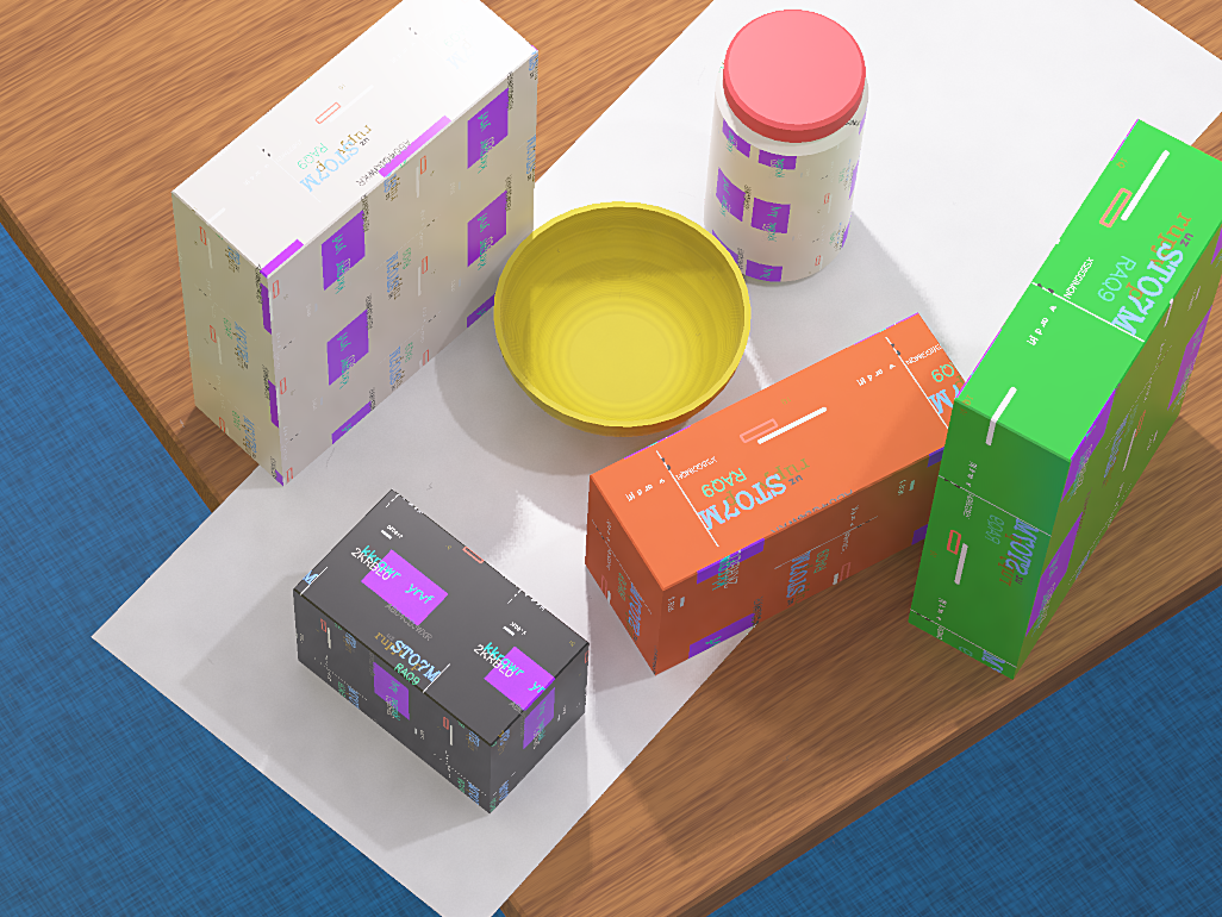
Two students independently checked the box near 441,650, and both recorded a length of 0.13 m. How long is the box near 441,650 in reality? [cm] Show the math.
True span ≈ 13.0 cm, as given
Answer: 13.0 cm
